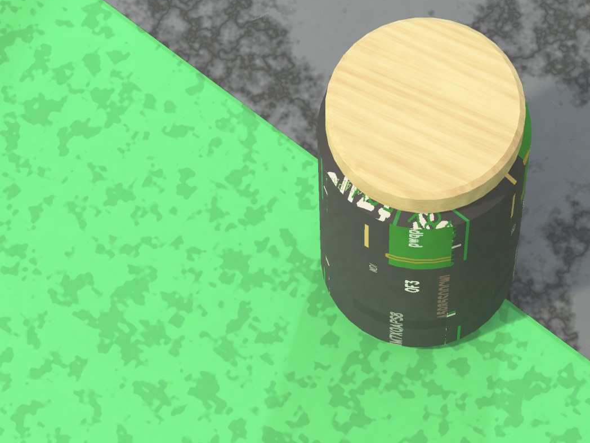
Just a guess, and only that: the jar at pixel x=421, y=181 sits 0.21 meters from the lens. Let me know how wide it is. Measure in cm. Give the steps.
Distance from the camera ≈ 106.6 cm
Edges: (318, 182), (526, 182)
Size in the image = 526 − 318 = 208 px
Focal length ≈ 3150 px
True size = distance from the camera × size in the image / focal length = 106.6 × 208 / 3150 = 7.0 cm
